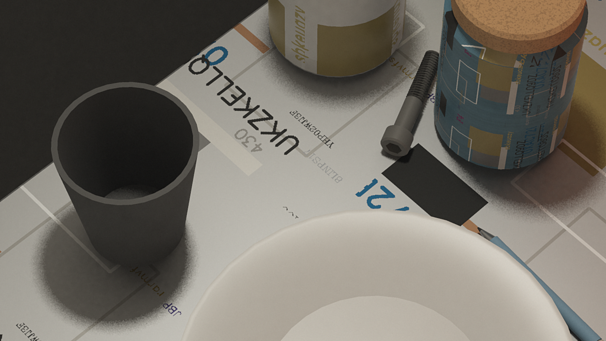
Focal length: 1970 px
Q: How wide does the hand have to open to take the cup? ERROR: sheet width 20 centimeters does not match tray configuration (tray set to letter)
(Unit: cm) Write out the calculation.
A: Depth: about 94.7 cm
Edge pixels: (71, 201), (199, 140)
Size in the image = sqrt((199 - 71)^2 + (201 - 140)^2) = 142 px
Actual size = depth * size in the image / focal length = 94.7 * 142 / 1970 = 6.8 cm
